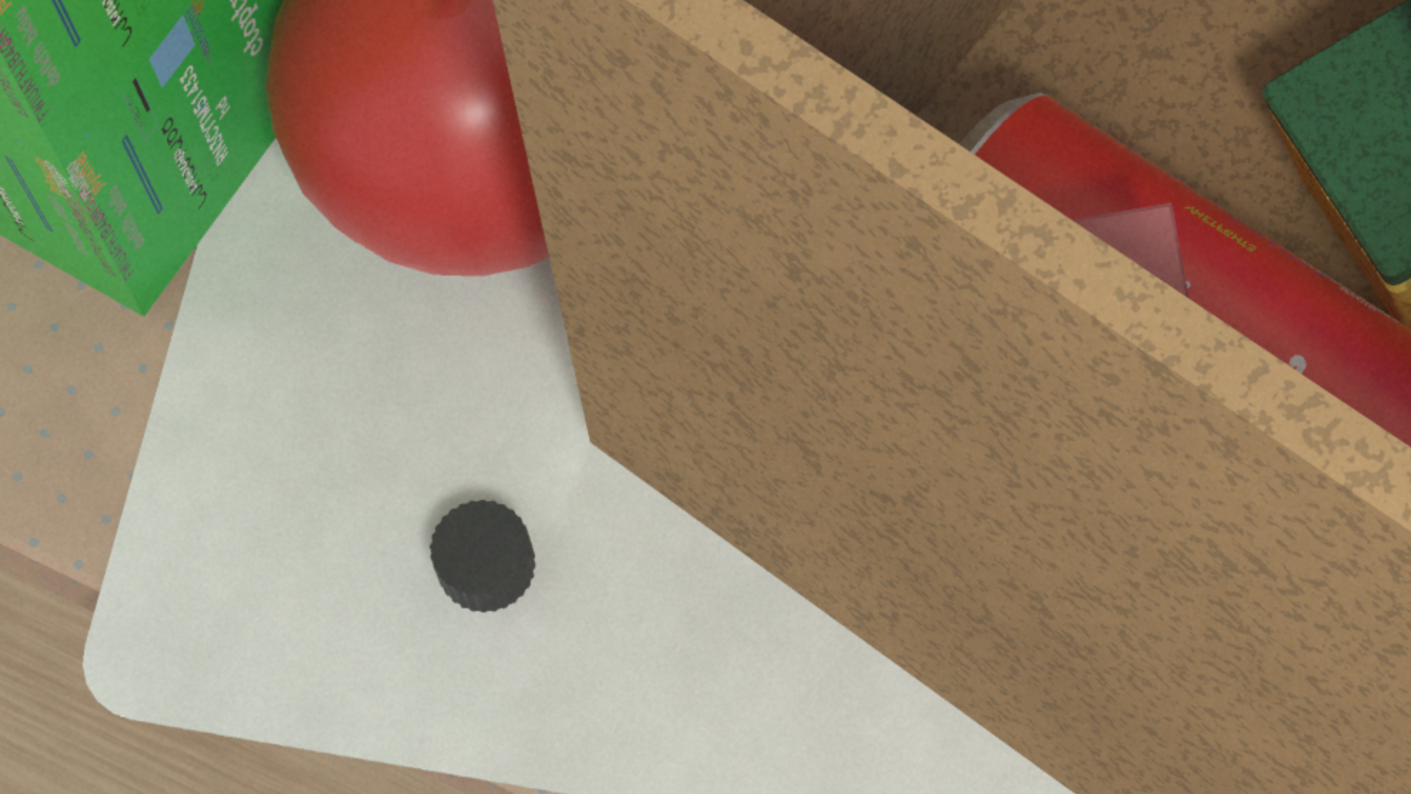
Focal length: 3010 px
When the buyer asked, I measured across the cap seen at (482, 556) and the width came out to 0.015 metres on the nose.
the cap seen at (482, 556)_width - 0.015 metres
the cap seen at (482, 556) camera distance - 0.462 metres
